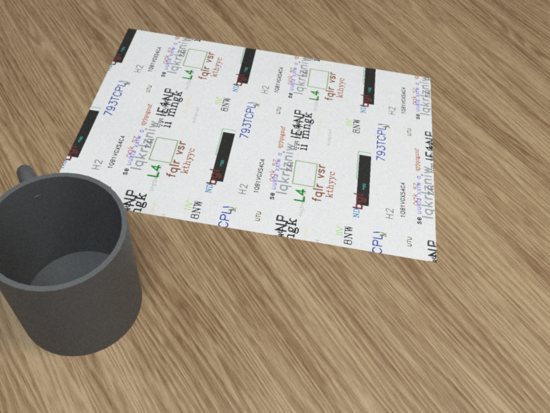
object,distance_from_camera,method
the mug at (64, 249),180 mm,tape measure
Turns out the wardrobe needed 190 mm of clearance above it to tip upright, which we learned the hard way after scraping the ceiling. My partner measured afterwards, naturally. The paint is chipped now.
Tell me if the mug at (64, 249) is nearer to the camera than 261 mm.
Yes
